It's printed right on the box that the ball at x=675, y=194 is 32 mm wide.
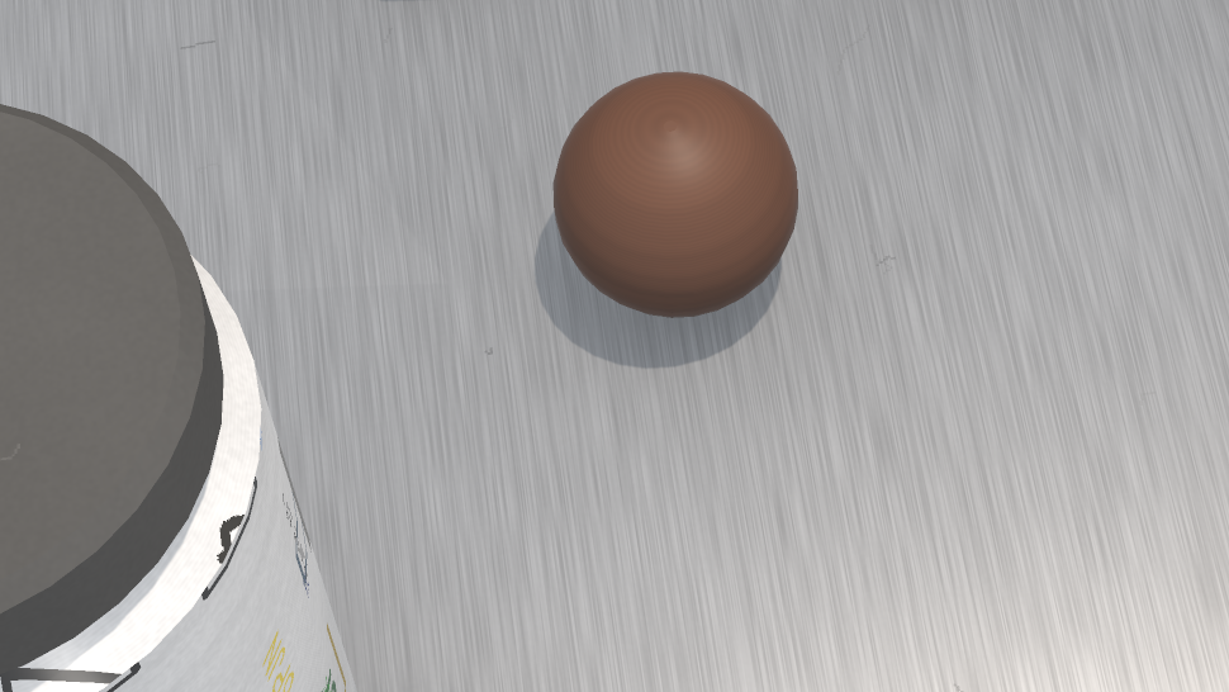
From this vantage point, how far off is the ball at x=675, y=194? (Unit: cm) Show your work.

True size ≈ 3.2 cm (given)
Opposite edges: (566, 139), (785, 249)
Apparent size = √((785 − 566)² + (249 − 139)²) = 245 px
Focal length ≈ 3260 px
Depth = focal length × true size ÷ apparent size = 3260 × 3.2 ÷ 245 = 42.6 cm
